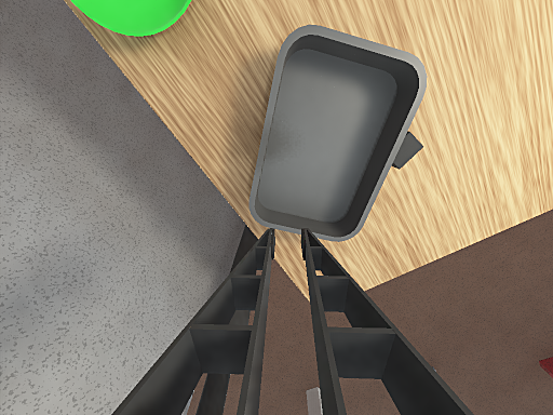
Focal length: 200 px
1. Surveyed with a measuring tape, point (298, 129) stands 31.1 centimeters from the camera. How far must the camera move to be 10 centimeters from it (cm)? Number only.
21.1
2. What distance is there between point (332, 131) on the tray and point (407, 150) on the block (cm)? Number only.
11.6
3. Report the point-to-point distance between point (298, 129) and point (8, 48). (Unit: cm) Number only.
87.1
